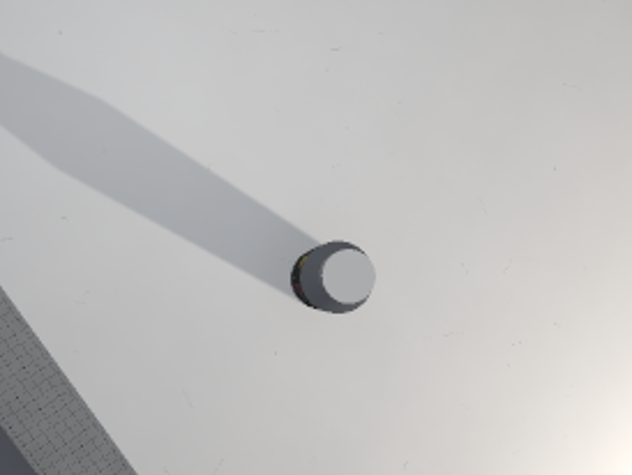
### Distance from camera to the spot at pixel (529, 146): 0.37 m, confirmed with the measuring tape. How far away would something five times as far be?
That comes to 1.85 m.

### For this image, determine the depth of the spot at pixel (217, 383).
The depth is 0.339 m.

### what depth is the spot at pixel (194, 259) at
0.343 m from the camera.

